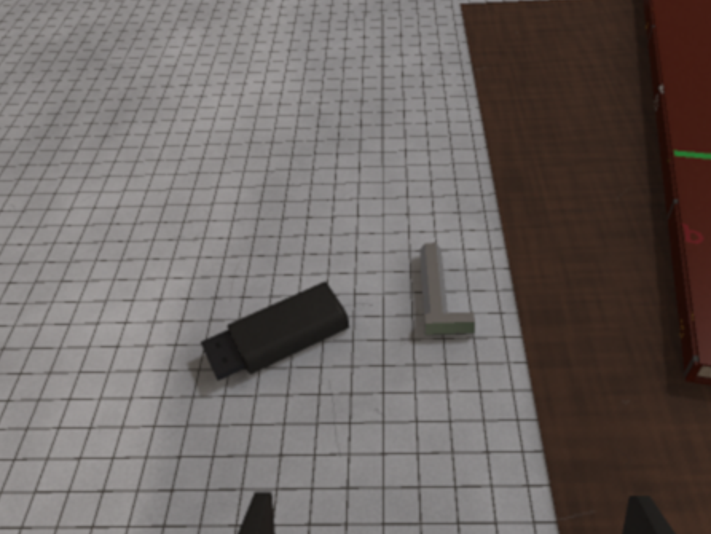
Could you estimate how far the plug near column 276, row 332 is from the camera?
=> About 189 millimetres.
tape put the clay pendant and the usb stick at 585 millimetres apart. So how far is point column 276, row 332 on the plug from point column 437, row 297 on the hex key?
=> About 51 millimetres.
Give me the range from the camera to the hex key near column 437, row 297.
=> About 197 millimetres.
